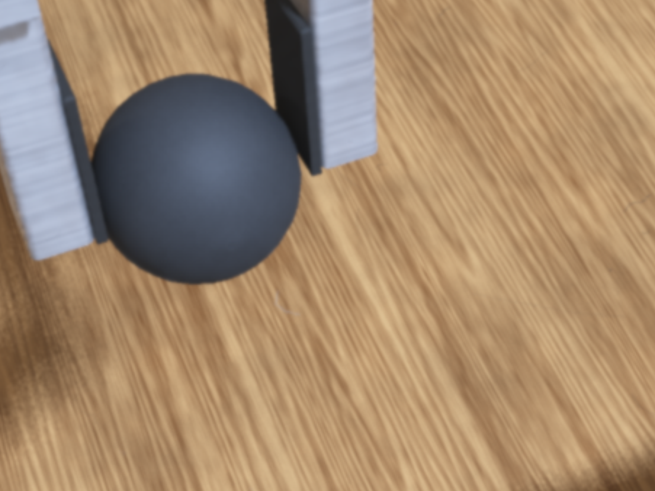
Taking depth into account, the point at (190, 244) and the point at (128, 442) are 0.3m apart.
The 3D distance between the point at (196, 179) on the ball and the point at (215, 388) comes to 0.31m.
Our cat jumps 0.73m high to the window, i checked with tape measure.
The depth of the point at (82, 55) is 0.64m.
